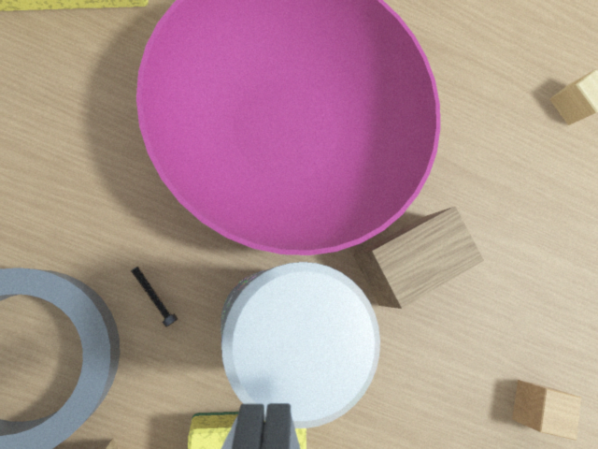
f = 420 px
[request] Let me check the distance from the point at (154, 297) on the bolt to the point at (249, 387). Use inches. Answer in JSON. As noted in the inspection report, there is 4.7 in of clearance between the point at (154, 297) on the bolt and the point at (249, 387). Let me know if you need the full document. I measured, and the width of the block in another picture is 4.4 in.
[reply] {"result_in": 4.7}
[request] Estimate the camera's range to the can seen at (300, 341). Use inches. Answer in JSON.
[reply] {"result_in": 6}
